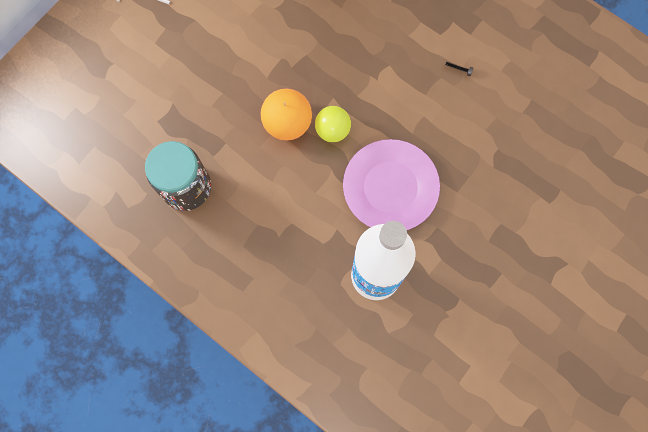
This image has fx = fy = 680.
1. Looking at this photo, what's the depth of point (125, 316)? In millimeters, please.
The range from the camera to point (125, 316) is 1852 mm.
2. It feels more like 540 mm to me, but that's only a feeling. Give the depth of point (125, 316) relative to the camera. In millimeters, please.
Along the camera's viewing axis, point (125, 316) is 1852 mm out.
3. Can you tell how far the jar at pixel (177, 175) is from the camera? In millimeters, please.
Relative to the camera, the jar at pixel (177, 175) sits at a depth of 974 mm.
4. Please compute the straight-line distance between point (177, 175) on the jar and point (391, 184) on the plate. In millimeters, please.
A straight line from point (177, 175) on the jar to point (391, 184) on the plate would be 333 mm long.
